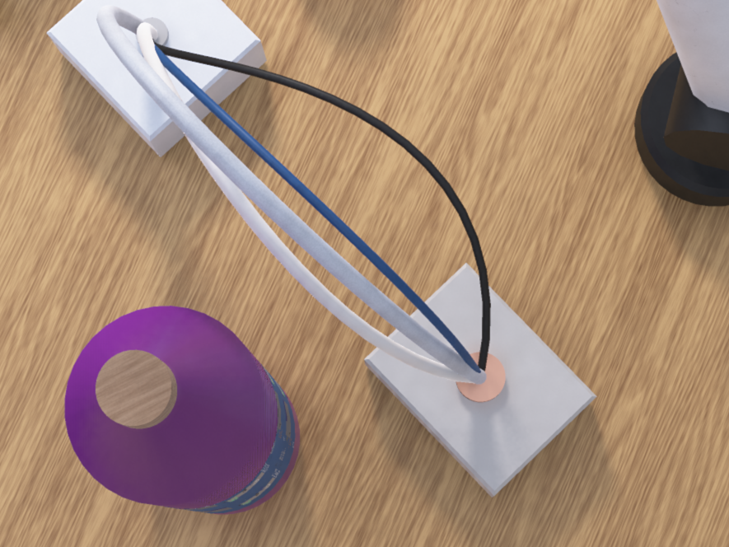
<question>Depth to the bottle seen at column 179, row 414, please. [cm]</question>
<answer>66.9 cm</answer>
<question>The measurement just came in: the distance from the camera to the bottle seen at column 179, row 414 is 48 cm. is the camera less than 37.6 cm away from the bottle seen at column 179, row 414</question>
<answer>nope</answer>
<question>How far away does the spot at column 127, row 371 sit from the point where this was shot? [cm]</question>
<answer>46.3 cm</answer>
